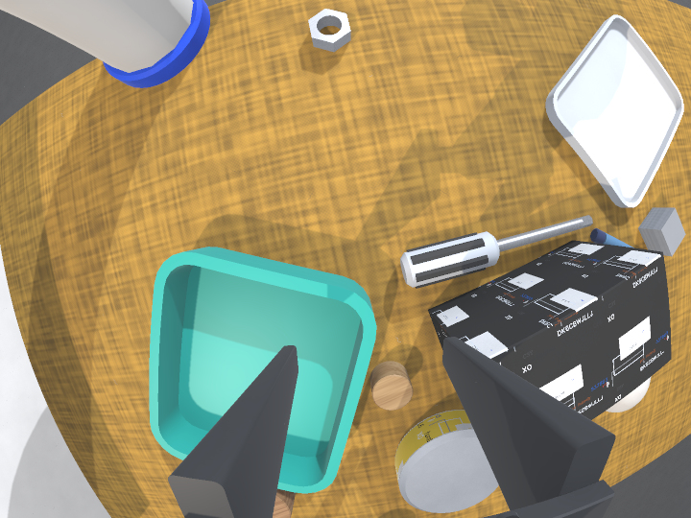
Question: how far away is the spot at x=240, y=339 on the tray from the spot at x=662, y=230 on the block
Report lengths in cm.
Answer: 32.9 cm

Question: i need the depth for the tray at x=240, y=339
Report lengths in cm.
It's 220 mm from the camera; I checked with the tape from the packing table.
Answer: 22 cm

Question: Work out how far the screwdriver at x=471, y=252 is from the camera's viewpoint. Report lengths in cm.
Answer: 19.3 cm

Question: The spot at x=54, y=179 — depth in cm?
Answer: 21.1 cm

